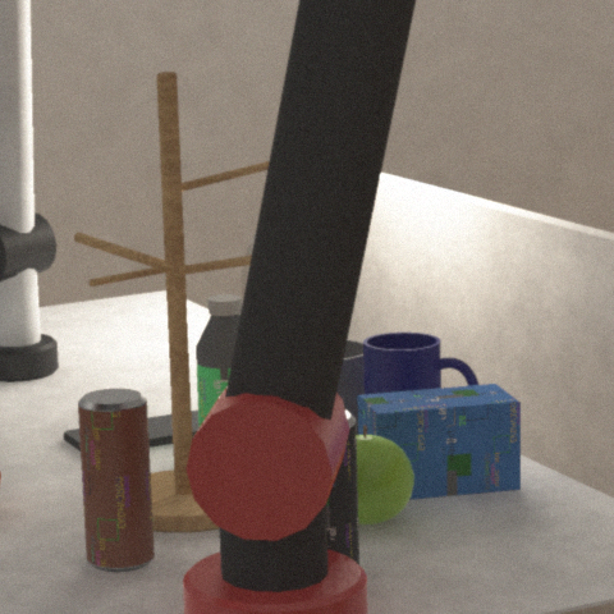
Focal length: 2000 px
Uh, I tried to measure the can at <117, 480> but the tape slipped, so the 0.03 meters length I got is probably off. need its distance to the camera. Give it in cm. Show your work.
Physical size ≈ 14.0 cm
Edge pixels: (111, 389), (120, 571)
Apparent size = √((120 - 111)² + (571 - 389)²) = 182 px
Depth = focal length × physical size / apparent size = 2000 × 14.0 / 182 = 153.8 cm
